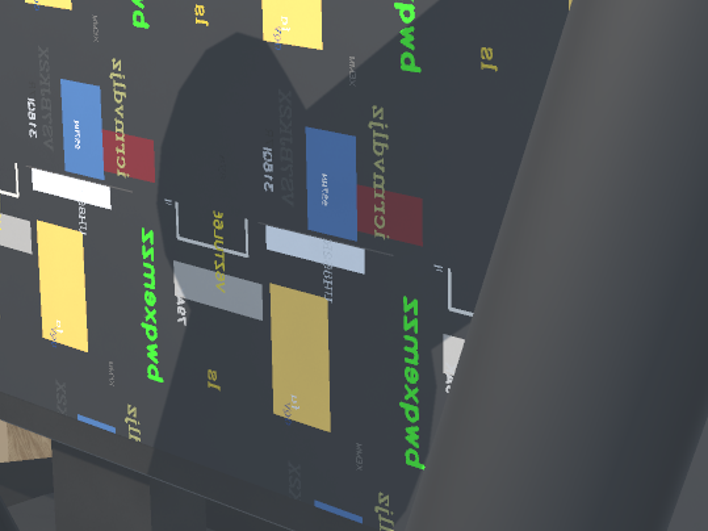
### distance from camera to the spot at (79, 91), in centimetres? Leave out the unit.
76.3

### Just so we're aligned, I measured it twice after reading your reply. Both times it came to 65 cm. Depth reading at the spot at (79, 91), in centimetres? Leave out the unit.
65

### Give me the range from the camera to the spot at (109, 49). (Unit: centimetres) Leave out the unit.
63.6

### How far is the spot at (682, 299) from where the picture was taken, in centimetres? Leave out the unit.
37.6

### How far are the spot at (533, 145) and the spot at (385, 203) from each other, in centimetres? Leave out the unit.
18.8

